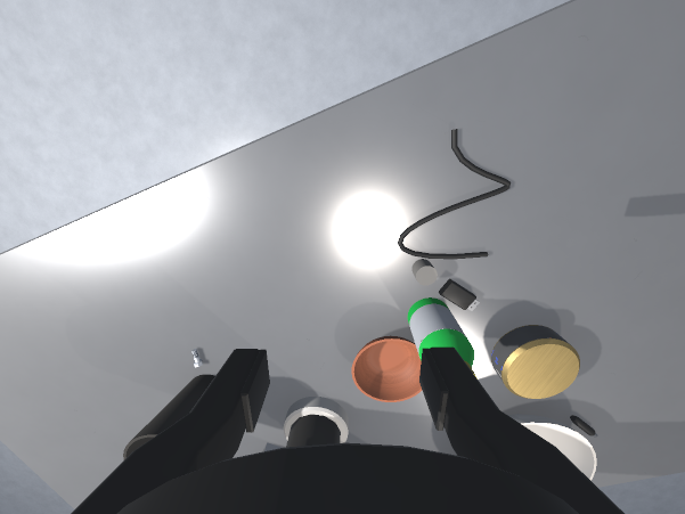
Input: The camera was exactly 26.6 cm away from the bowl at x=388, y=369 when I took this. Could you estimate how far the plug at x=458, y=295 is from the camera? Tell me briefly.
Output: It's 23.1 cm away.
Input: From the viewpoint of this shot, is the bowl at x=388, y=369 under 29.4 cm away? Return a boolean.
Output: True
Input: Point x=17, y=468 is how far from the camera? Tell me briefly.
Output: 126.4 cm.
